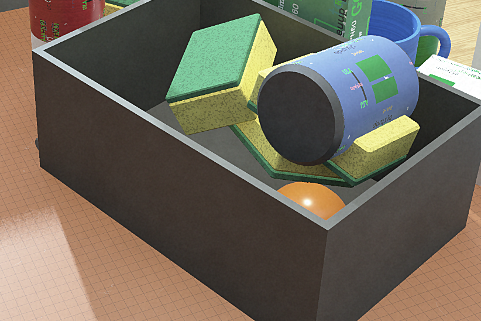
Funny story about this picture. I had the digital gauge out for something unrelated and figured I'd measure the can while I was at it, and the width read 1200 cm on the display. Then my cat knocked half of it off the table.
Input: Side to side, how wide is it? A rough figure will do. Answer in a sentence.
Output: About 7 cm, going by the photo. Is 1200 cm a typo?
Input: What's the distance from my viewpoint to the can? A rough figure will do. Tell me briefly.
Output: Close to 67 cm.
